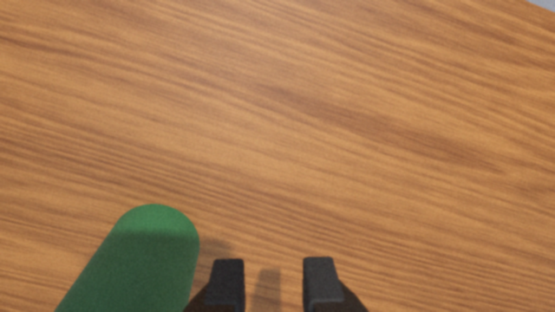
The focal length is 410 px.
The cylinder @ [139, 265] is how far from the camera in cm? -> Depth: 14 centimetres.
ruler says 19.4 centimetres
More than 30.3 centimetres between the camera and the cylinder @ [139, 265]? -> no
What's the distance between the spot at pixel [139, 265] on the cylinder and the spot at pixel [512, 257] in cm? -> It comes to 25.4 centimetres.
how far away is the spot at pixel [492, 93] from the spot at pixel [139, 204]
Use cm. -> I get 23.3 centimetres.
